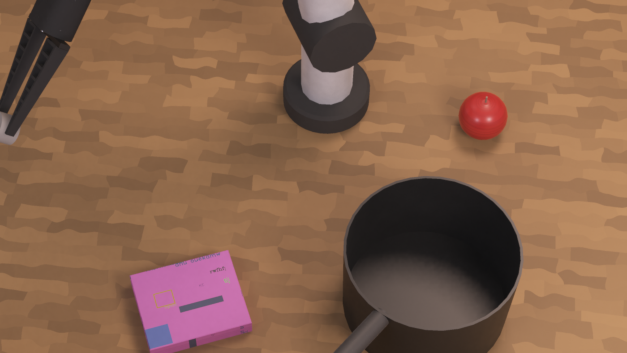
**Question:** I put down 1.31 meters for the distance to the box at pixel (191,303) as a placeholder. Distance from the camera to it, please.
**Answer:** 1.52 meters

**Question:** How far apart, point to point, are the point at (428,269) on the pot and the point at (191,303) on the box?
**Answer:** 0.29 meters

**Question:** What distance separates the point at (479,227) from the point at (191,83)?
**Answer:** 0.44 meters

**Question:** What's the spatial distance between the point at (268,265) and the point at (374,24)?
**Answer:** 0.41 meters

